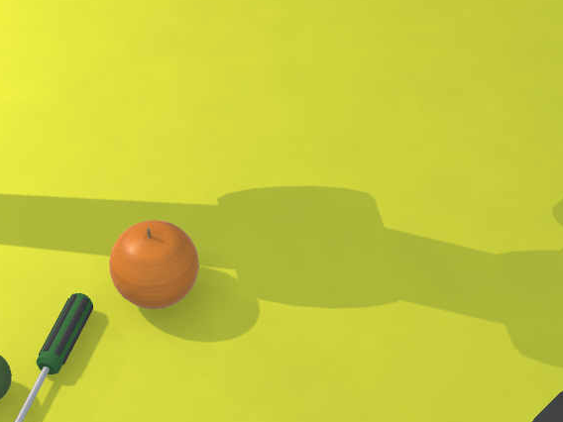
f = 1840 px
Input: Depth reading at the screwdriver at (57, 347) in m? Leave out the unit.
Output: 1.48
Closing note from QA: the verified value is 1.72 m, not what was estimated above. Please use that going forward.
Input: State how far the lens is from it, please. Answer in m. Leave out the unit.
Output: 1.72
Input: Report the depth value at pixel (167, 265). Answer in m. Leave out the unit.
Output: 1.72
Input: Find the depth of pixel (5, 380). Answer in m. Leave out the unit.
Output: 1.69
